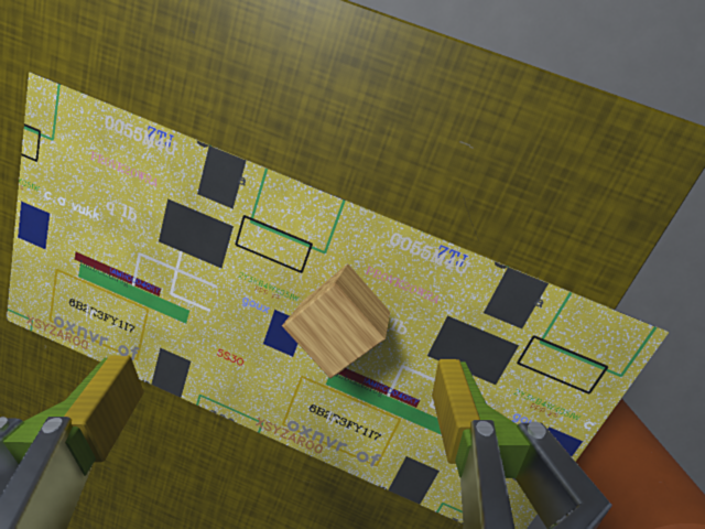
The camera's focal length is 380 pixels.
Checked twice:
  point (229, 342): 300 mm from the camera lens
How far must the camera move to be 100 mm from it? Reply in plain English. Going by the figure you gave, it's 200 mm.
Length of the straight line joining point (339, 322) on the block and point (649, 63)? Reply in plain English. It comes to 904 mm.
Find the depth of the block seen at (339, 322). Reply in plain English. It's 229 mm away.
